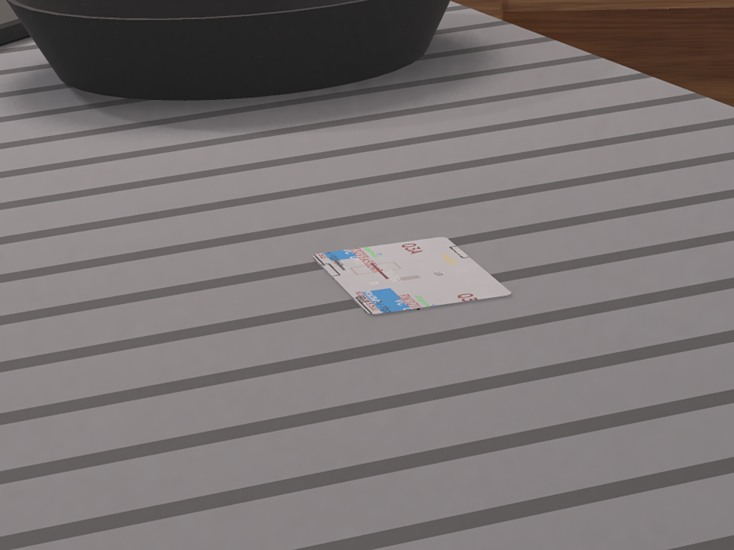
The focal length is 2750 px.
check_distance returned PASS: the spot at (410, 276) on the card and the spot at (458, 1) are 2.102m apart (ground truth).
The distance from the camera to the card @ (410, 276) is 1.362m.
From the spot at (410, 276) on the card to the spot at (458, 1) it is 2.102m.
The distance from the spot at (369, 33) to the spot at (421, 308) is 0.498m.
